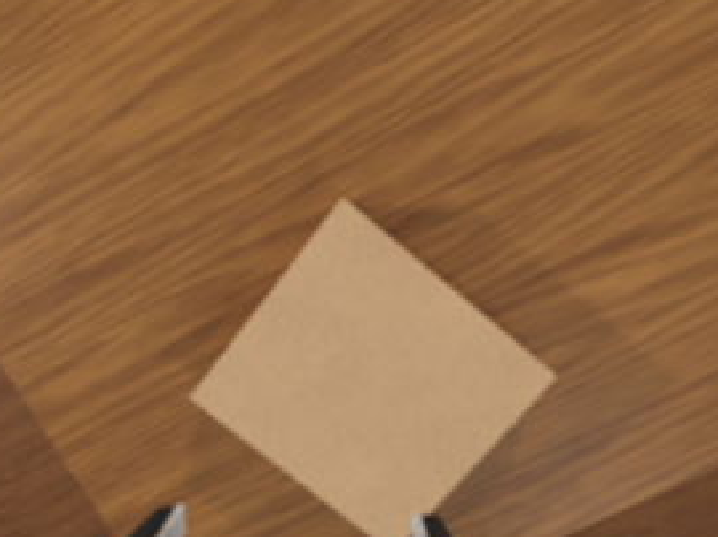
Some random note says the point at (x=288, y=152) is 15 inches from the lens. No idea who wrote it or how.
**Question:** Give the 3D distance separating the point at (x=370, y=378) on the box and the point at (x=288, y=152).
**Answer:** ~7 inches.

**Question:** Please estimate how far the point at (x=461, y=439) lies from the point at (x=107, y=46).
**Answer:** ~16 inches.

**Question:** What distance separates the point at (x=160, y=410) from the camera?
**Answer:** ~17 inches.

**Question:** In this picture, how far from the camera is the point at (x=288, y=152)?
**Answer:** ~17 inches.

